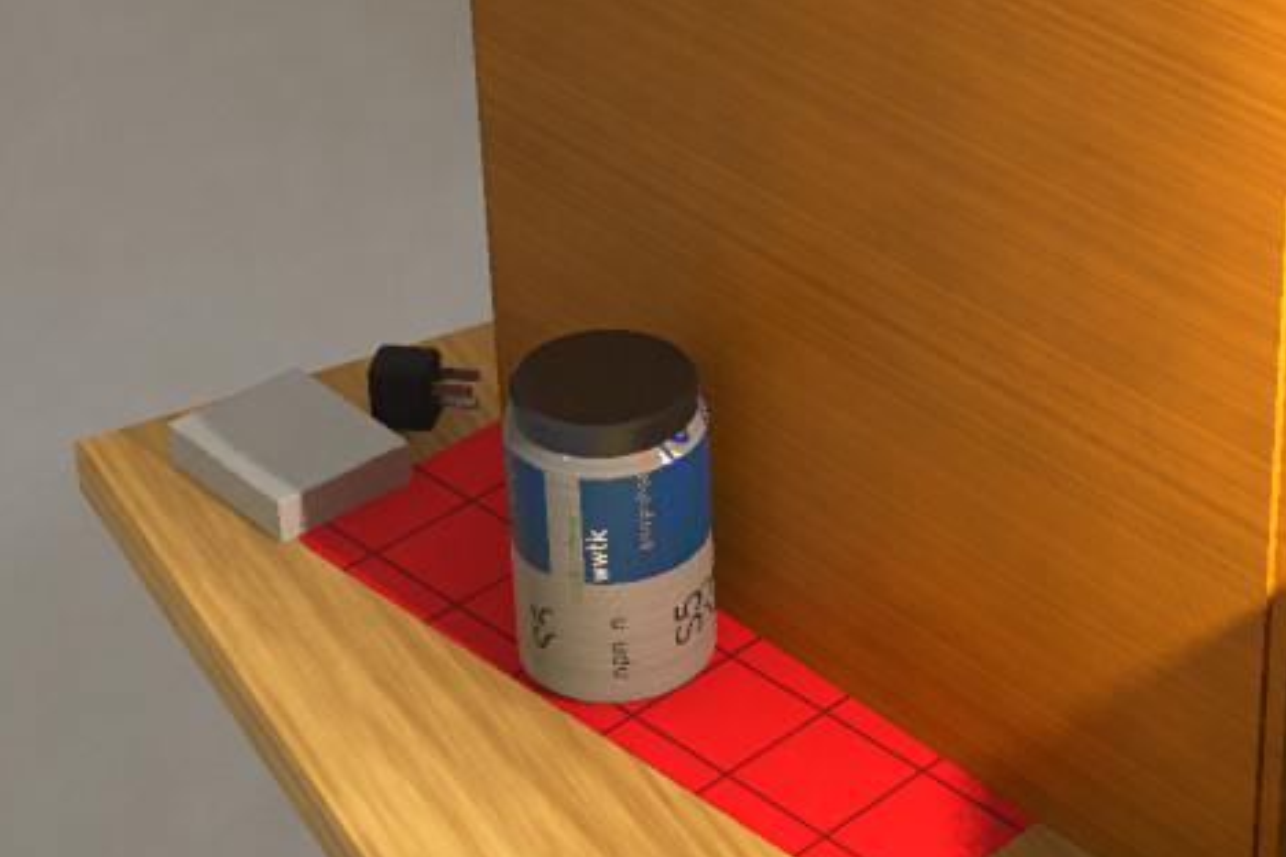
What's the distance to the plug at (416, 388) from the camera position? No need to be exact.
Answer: approx. 158 cm
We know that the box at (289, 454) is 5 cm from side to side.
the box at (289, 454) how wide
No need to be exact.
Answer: 5 cm
